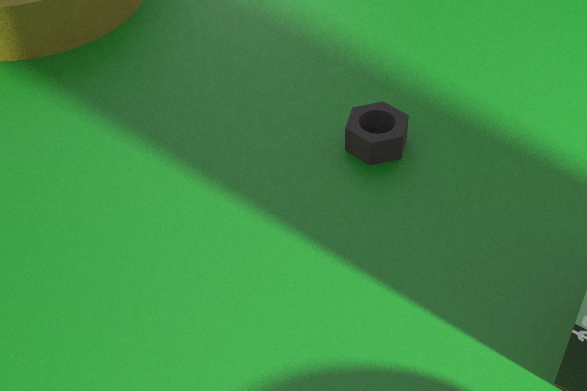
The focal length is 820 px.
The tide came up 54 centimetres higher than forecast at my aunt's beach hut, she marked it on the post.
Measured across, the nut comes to 2 centimetres.
